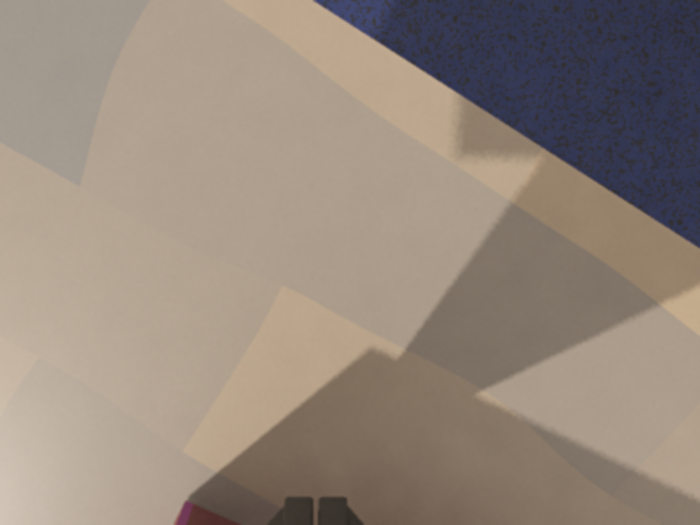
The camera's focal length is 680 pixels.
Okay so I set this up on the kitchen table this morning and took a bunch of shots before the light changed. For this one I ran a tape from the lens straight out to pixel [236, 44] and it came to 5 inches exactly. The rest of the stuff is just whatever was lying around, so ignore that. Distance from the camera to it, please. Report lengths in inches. It's 5 inches.
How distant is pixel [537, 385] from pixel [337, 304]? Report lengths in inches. 1.8 inches
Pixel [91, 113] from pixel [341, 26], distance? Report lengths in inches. Straight line: 2 inches.
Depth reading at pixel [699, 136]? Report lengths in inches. 35.8 inches.
